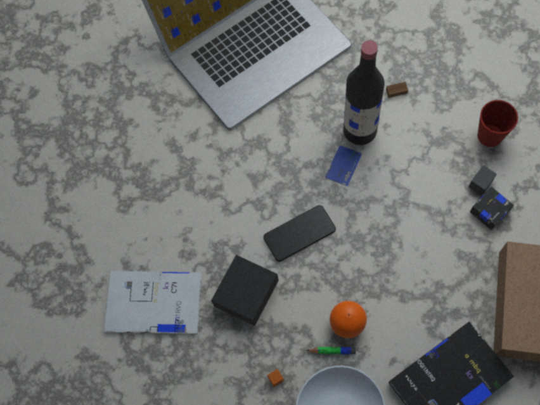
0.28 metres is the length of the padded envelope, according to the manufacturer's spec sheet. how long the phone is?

0.15 metres

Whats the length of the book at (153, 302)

0.19 metres

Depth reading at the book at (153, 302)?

1.43 metres

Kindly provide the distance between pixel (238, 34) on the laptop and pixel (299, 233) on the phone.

0.51 metres

